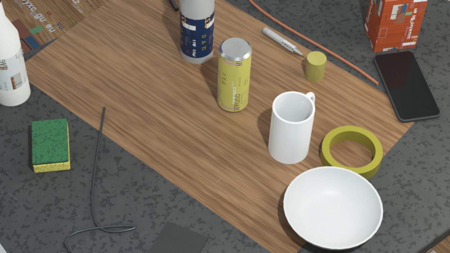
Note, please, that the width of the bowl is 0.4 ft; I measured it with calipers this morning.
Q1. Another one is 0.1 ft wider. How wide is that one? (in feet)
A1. 0.5 ft.

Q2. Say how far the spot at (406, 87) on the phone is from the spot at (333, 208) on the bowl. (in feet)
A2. 0.8 ft.

